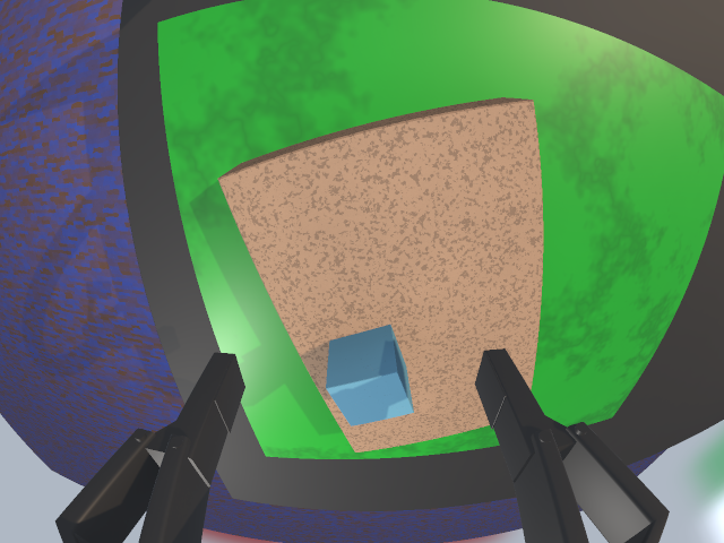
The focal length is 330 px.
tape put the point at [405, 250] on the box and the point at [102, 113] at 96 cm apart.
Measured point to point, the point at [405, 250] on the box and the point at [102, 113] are 96 cm apart.
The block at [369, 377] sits 11 cm from the camera.
